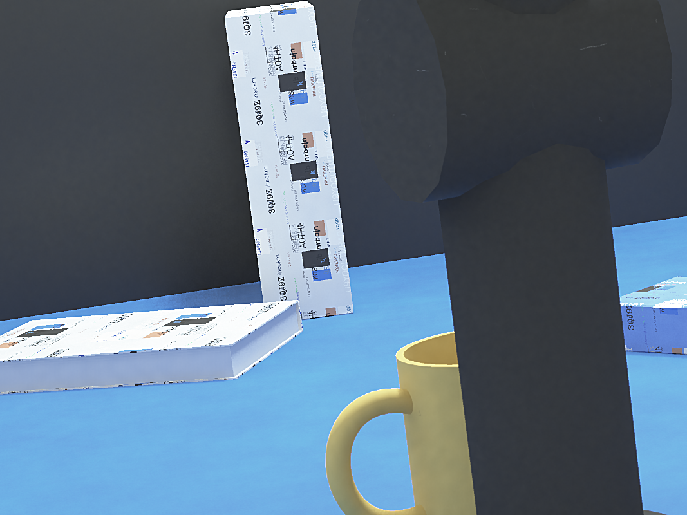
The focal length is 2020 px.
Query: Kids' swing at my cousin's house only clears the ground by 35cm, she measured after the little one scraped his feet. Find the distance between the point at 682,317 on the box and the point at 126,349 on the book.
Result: about 34.3cm
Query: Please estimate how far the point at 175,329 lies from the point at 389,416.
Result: about 25.6cm
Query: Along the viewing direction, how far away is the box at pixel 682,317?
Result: about 111.8cm
